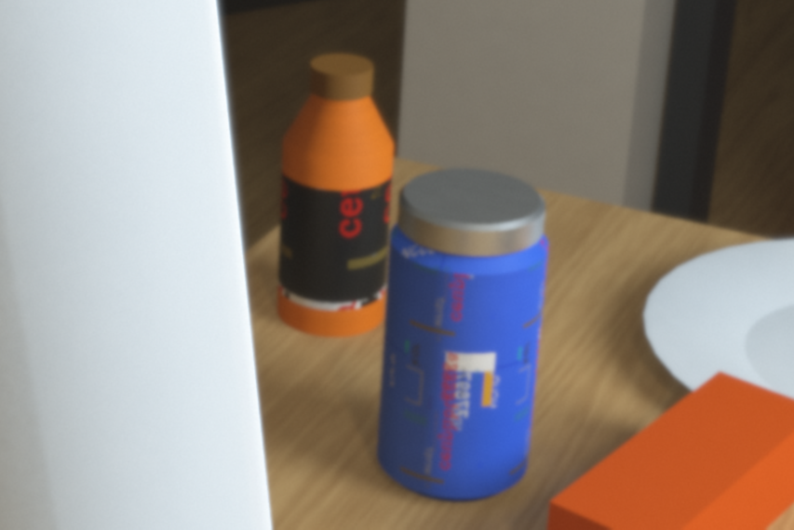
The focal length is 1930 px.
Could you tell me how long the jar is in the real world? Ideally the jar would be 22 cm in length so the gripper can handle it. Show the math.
Depth ≈ 80.8 cm
Endpoints: (453, 501), (473, 168)
Size in the image = √((473 − 453)² + (501 − 168)²) = 334 px
Actual size = depth × size in the image / focal length = 80.8 × 334 / 1930 = 14.0 cm
